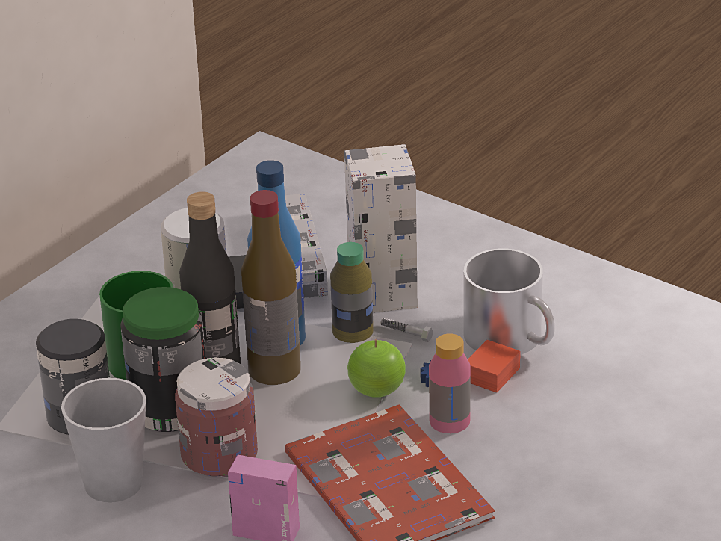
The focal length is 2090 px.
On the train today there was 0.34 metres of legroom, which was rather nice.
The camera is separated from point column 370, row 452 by 2.2 metres.
